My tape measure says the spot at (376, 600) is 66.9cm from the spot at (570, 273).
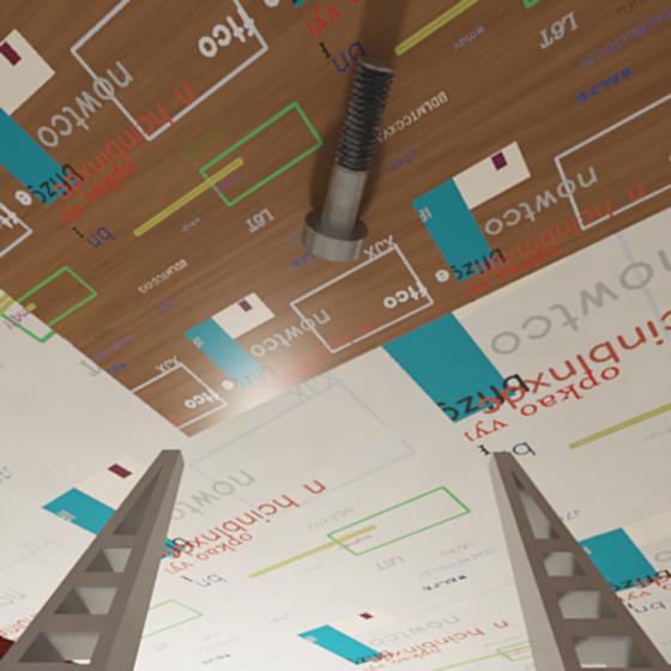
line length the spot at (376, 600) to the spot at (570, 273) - 66.9cm.
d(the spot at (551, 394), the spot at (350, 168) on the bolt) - 35.1cm.
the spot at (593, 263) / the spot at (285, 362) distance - 30.5cm.
